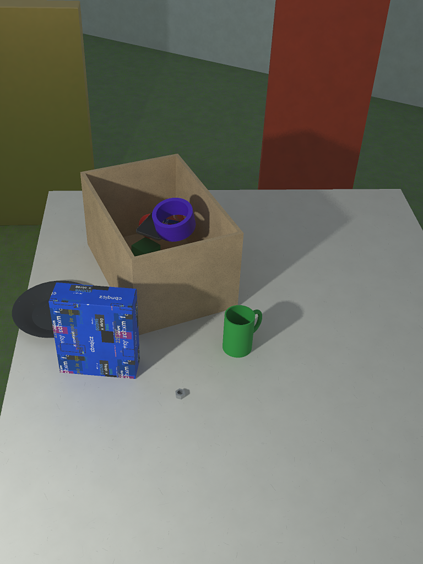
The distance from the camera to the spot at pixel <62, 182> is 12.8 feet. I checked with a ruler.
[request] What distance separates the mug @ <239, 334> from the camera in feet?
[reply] 5.7 feet from the camera.
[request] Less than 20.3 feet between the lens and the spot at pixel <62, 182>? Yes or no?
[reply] yes
